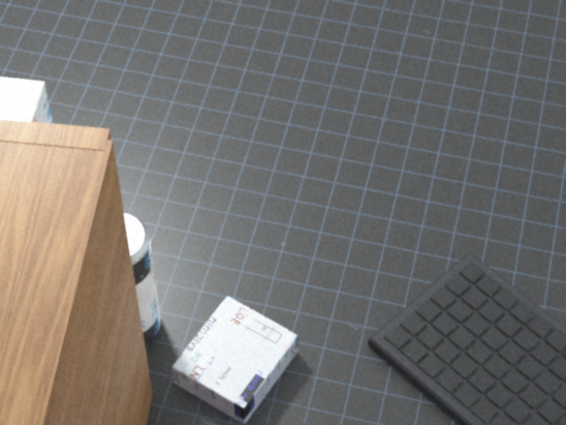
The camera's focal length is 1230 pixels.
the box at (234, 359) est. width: 0.075m
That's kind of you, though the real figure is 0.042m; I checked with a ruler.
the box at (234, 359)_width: 0.042m
